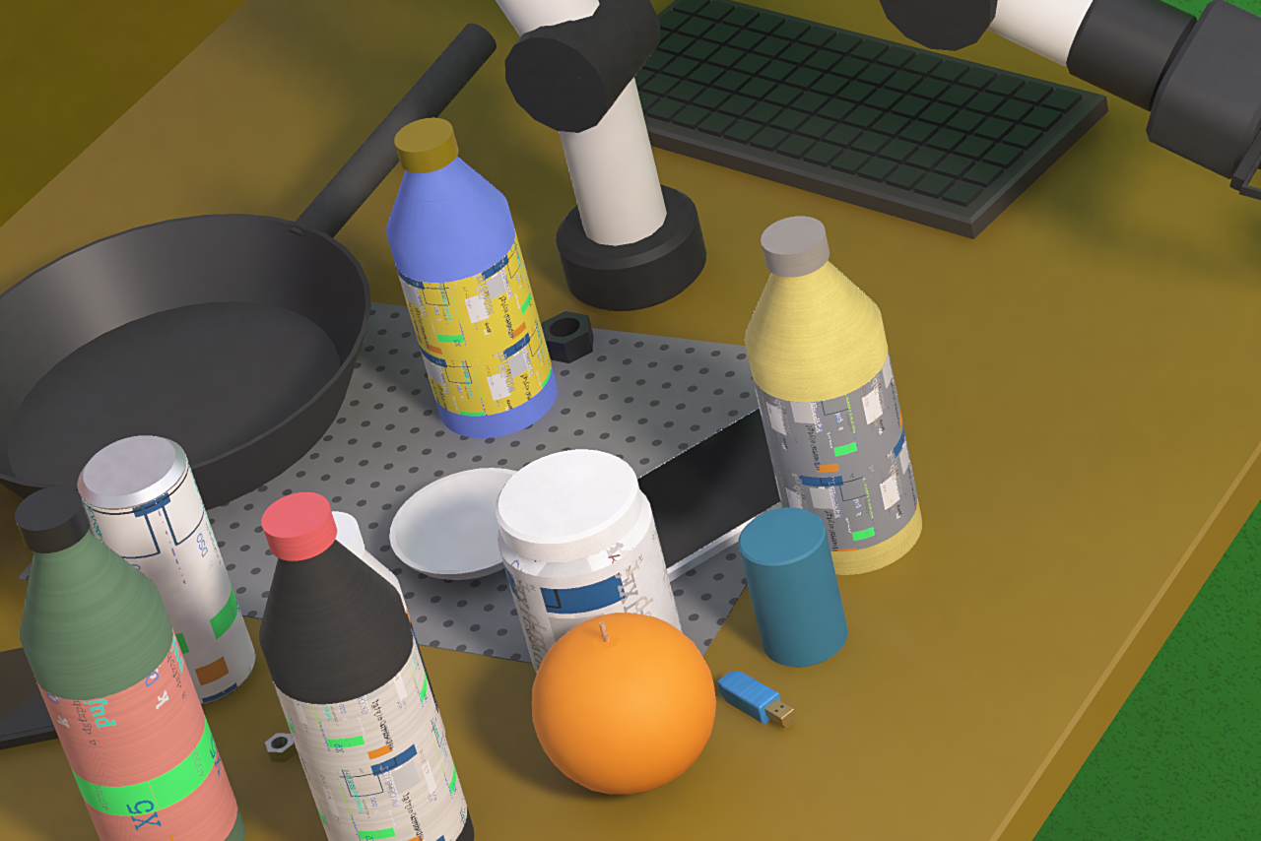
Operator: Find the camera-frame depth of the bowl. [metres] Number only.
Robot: 1.86
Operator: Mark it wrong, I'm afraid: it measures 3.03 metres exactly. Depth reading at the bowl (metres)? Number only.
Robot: 3.03
